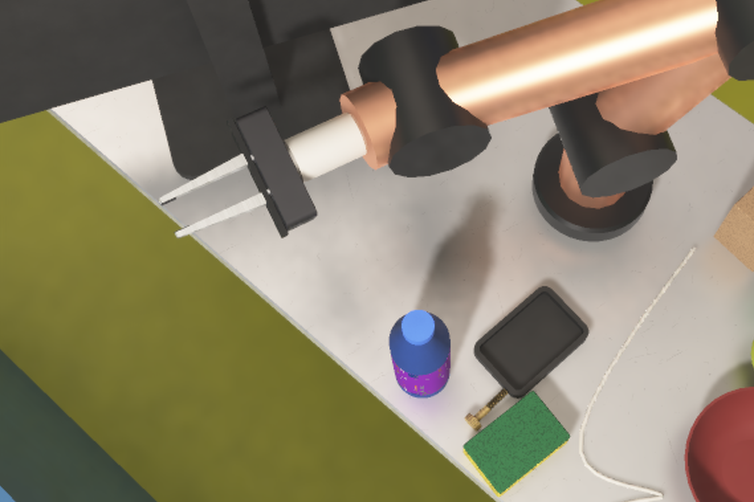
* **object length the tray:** 11.2cm
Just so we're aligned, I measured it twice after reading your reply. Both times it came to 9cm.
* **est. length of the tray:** 9cm
